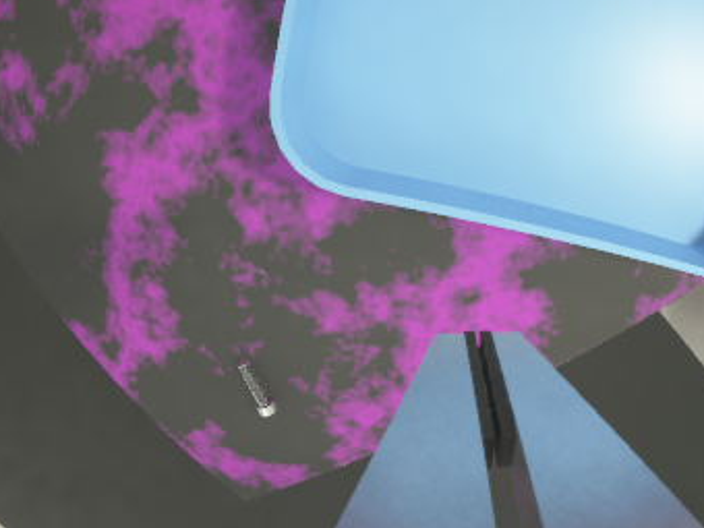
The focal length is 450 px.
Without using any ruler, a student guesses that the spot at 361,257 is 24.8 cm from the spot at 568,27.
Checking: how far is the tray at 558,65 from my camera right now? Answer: around 18.1 cm
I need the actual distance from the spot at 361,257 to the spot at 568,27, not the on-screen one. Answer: around 15.6 cm
